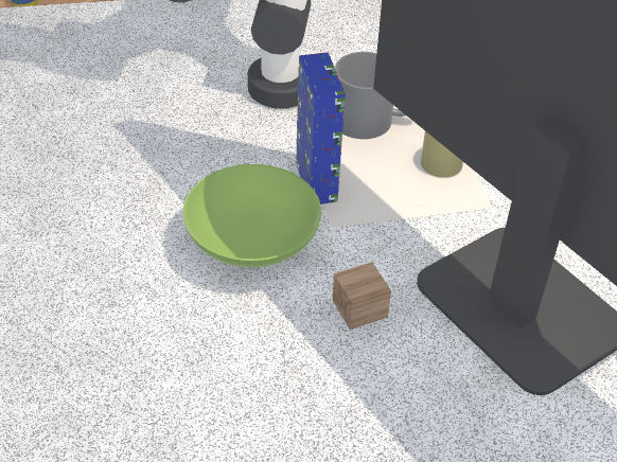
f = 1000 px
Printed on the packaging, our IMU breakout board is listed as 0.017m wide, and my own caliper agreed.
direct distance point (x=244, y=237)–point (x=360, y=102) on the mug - 0.263m
